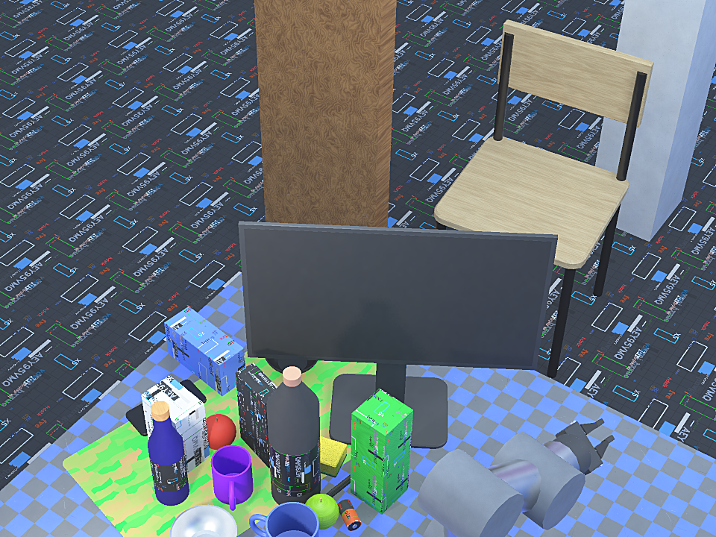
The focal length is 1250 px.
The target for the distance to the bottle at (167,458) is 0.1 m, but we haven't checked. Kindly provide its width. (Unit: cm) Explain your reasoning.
Distance ≈ 211.9 cm
Edge pixels: (149, 455), (183, 450)
Size in pixels = √((183 - 149)² + (455 - 450)²) = 34 px
True size = distance · size in pixels / focal length = 211.9 · 34 / 1250 = 5.8 cm
